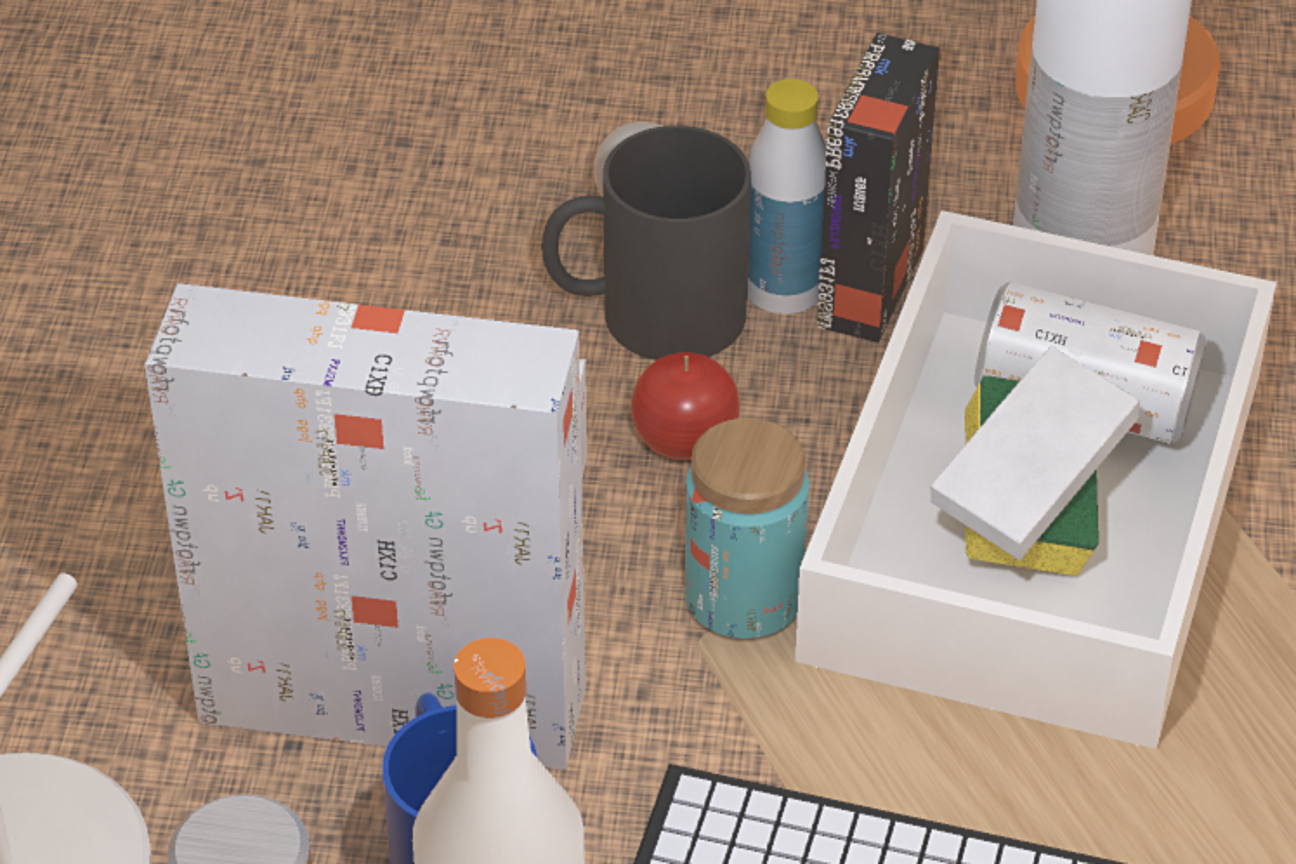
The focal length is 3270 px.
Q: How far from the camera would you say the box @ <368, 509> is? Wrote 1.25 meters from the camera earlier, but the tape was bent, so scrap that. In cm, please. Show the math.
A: Real size ≈ 20.7 cm
Edge pixels: (164, 502), (581, 551)
Size in the image = √((581 − 164)² + (551 − 502)²) = 420 px
Distance = focal length × real size ÷ size in the image = 3270 × 20.7 ÷ 420 = 161.2 cm
